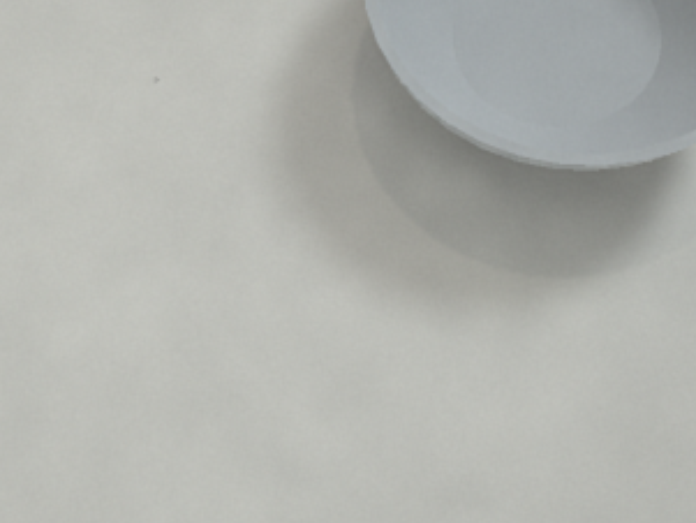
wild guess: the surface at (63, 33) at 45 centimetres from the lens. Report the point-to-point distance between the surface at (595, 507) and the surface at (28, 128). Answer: 19.3 centimetres.
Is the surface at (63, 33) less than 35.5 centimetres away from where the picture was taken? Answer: Yep.
